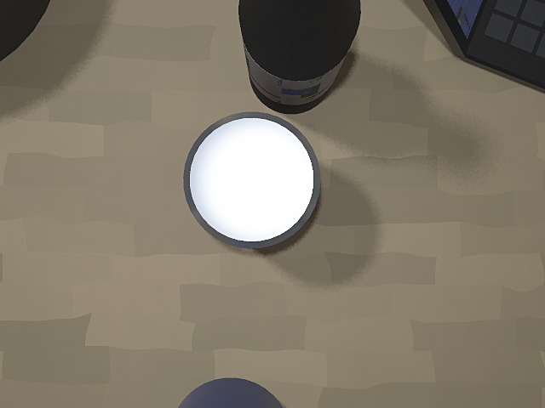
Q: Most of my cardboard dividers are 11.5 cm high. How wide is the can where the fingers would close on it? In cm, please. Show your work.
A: Distance from the camera ~ 33.6 cm
Edges: (183, 179), (319, 179)
Span in pixels = 319 - 183 = 136 px
Focal length ~ 630 px
Physical span = distance from the camera * span in pixels / focal length = 33.6 * 136 / 630 = 7.3 cm
